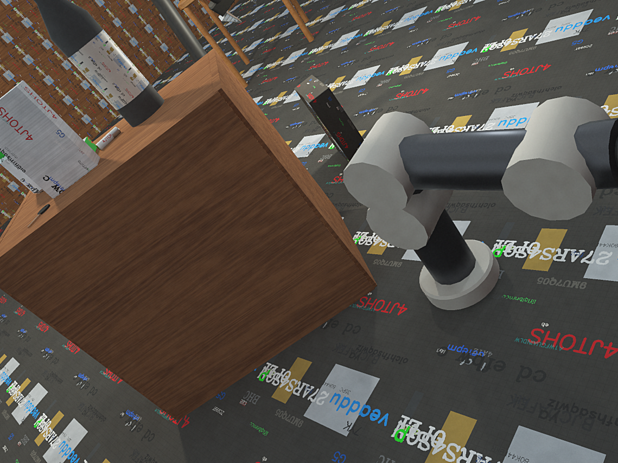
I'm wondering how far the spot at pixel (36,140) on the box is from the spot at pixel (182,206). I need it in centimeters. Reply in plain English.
It comes to 26 cm.

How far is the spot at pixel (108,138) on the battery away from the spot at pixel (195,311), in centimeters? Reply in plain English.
Around 35.2 cm, point to point.

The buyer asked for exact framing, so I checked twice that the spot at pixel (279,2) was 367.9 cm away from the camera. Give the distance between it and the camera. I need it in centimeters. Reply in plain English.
367.9 cm from the camera.

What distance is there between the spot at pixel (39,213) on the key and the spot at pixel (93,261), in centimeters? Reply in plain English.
I get 12.1 cm.

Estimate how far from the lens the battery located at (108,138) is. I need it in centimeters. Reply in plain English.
The depth is 100.2 cm.

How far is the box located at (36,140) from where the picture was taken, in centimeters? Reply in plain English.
It's 89.2 cm away.

